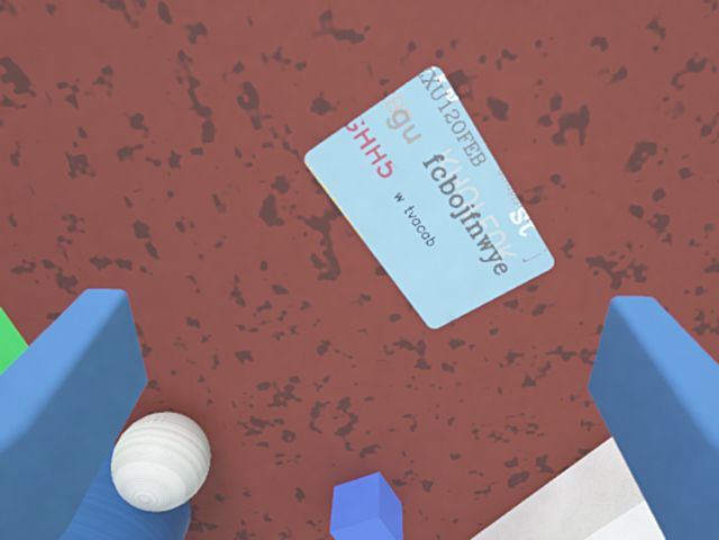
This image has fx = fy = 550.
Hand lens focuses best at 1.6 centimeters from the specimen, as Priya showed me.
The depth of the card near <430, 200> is 19.3 centimeters.
